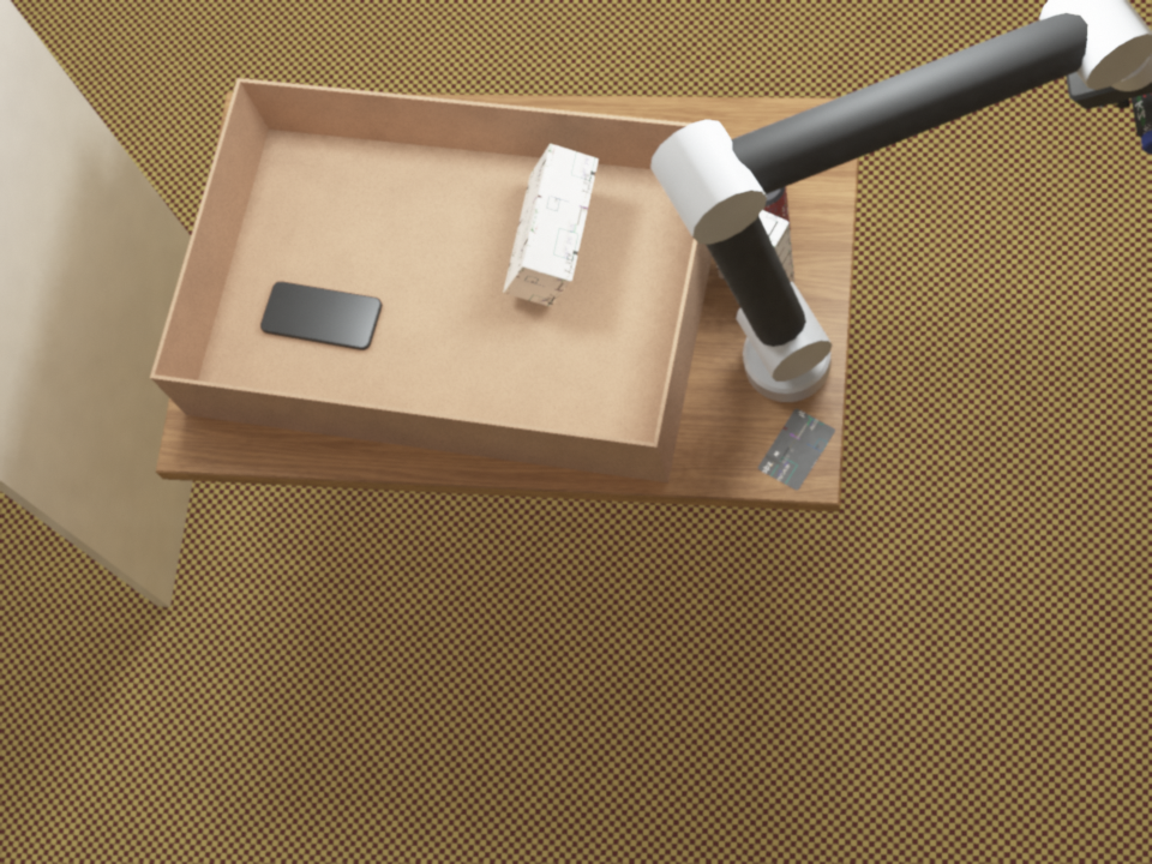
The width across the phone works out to 0.07 m.
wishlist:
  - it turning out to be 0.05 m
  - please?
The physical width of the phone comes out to 0.07 m.
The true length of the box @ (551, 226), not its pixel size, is 0.18 m.
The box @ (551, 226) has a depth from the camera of 2.17 m.
